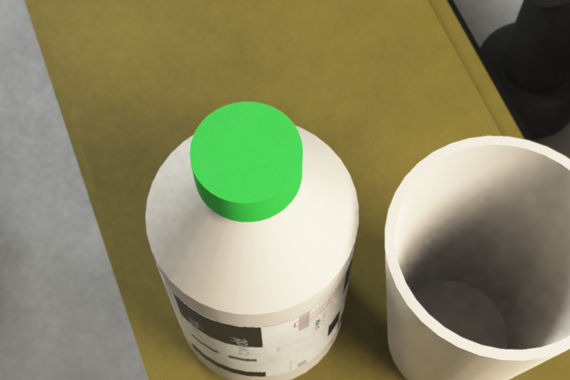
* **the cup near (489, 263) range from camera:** 34.7 cm
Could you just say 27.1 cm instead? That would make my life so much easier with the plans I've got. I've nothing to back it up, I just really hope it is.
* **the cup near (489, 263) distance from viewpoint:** 34.7 cm
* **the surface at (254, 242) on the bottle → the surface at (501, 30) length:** 36.3 cm
